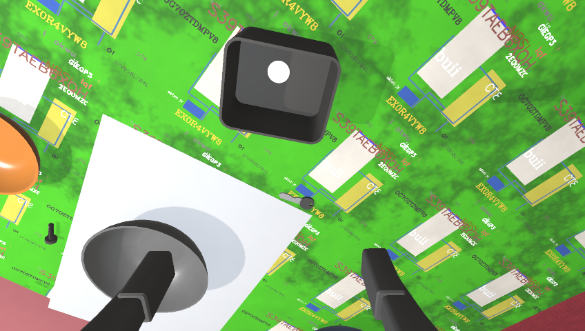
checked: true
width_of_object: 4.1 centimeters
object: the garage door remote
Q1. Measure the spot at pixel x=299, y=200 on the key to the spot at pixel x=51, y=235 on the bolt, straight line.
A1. Around 34.7 centimeters.

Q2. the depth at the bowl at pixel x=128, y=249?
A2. Roughly 44.5 centimeters from the viewpoint.

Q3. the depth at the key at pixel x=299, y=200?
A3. 39.6 centimeters from the camera.

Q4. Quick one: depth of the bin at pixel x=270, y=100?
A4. Approximately 33.1 centimeters.

